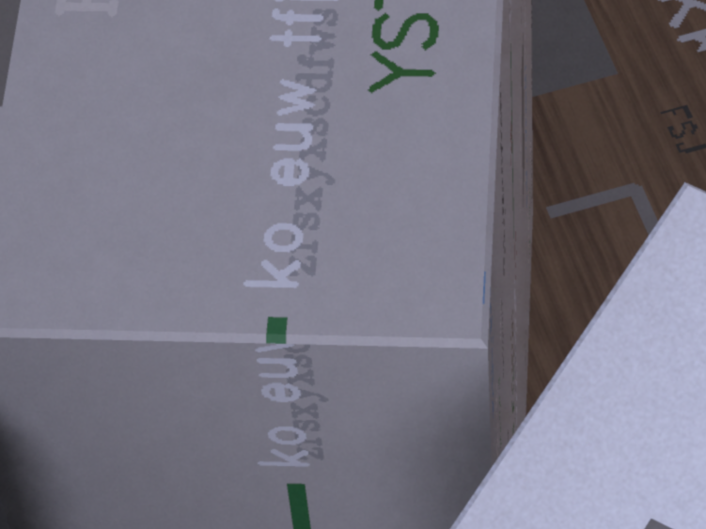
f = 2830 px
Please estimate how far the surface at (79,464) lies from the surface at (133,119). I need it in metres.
Somewhere around 0.044 m.

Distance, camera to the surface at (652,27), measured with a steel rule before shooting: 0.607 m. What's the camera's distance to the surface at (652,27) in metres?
0.607 m.

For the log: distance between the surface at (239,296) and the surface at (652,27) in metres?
Straight line: 0.289 m.

